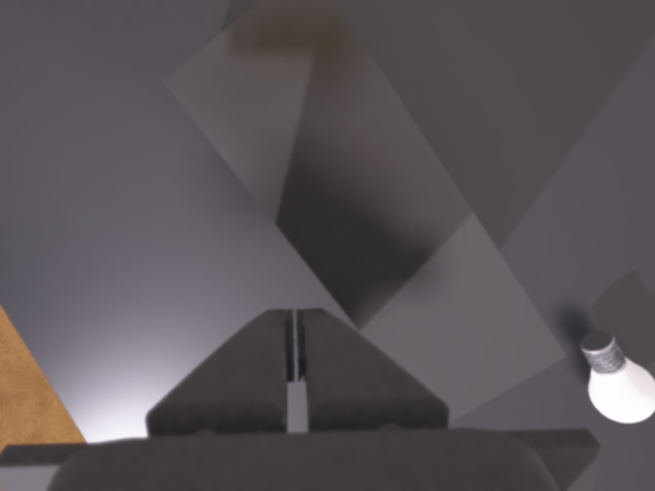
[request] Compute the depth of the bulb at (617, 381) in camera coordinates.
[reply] The bulb at (617, 381) sits 23.5 centimeters from the camera.
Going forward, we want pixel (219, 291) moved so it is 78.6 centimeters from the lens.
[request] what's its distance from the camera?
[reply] The distance between the lens and pixel (219, 291) is 23.4 centimeters.
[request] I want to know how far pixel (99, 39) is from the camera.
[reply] Relative to the camera, pixel (99, 39) sits at a depth of 19.7 centimeters.
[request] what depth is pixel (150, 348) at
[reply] The z-distance from the camera to pixel (150, 348) is 24.2 centimeters.
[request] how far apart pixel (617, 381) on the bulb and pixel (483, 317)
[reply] As the crow flies, pixel (617, 381) on the bulb to pixel (483, 317) is 11.1 centimeters.
